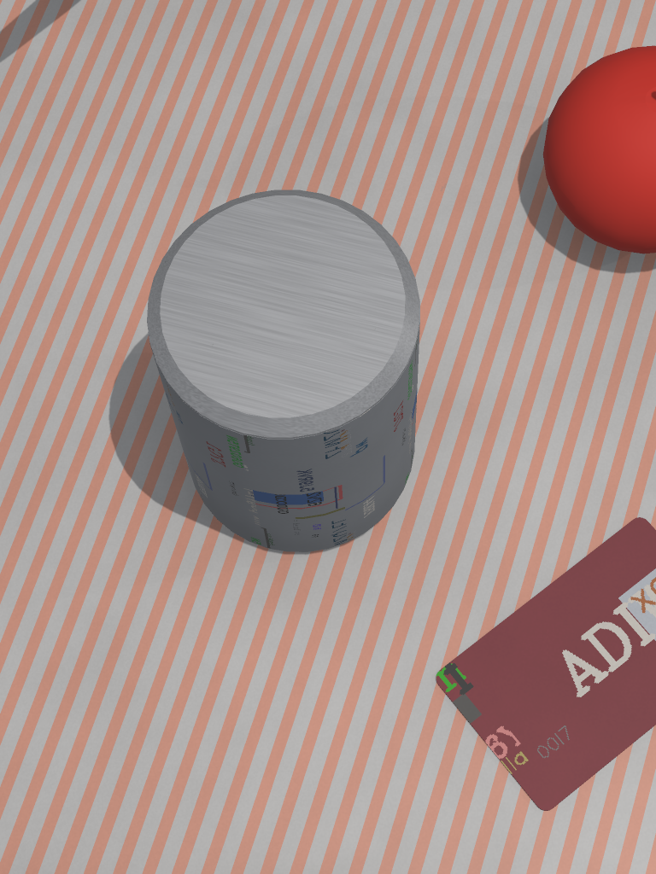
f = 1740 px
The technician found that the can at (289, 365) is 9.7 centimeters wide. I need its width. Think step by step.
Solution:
Physical size ≈ 9.7 cm (given)
So the width is 9.7 cm.
